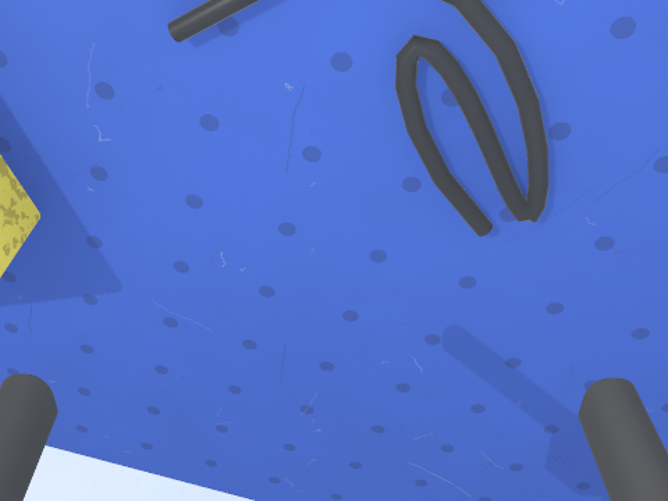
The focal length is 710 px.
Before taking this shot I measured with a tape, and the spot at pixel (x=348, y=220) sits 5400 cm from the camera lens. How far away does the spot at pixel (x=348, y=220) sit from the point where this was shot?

Roughly 21.8 cm. The 5400 cm figure must have the wrong number or unit.

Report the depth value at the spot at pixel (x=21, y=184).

22.4 cm

